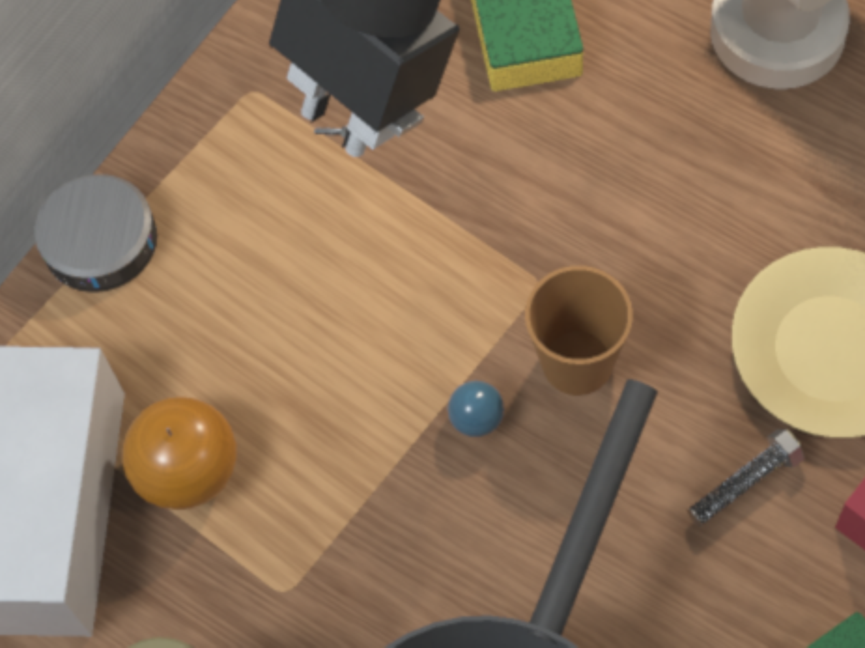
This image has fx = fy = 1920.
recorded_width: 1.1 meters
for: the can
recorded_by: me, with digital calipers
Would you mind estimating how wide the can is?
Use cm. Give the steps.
1.1 meters can't be right, so I'll go by the picture.
Distance from the camera ≈ 140.4 cm
Edge pixels: (44, 259), (147, 207)
Apparent size = √((147 - 44)² + (259 - 207)²) = 115 px
Physical size = distance from the camera × apparent size / focal length = 140.4 × 115 / 1920 = 8.4 cm
